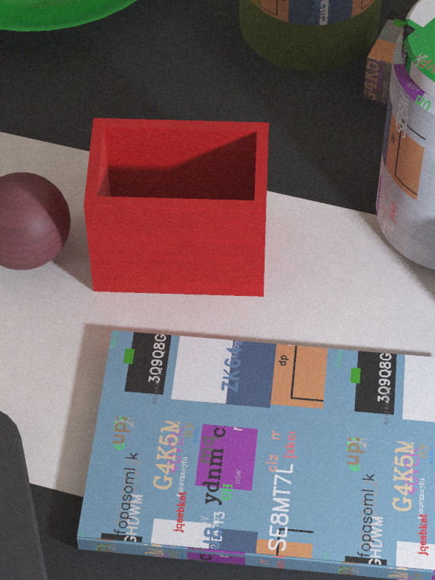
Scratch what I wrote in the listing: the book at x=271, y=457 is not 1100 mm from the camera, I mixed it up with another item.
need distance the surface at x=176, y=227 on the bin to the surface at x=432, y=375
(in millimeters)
156

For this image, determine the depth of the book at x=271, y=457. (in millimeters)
848

